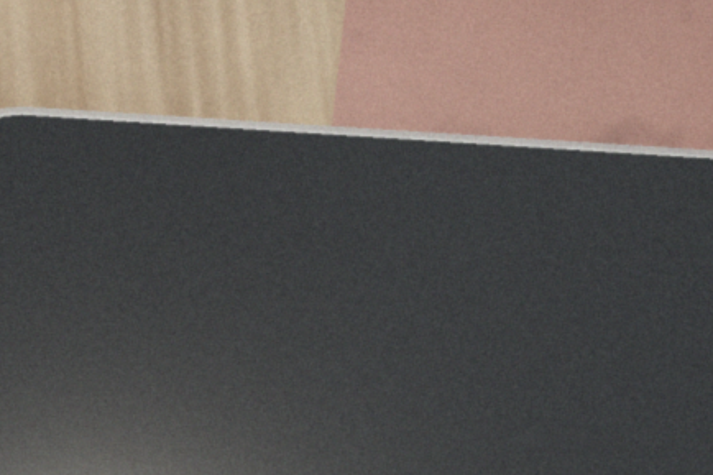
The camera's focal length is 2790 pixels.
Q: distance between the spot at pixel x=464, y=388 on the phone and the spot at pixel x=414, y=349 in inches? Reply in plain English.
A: The 3D distance between the spot at pixel x=464, y=388 on the phone and the spot at pixel x=414, y=349 comes to 0.3 inches.
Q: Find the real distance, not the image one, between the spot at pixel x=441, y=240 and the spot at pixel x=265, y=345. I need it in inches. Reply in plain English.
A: The vector from the spot at pixel x=441, y=240 to the spot at pixel x=265, y=345 has a length of 1.2 inches.
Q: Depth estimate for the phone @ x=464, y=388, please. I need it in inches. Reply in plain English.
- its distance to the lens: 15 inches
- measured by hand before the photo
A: The depth of the phone @ x=464, y=388 is 15 inches.
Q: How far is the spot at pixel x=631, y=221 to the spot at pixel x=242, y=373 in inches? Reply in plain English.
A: As the crow flies, the spot at pixel x=631, y=221 to the spot at pixel x=242, y=373 is 2.3 inches.
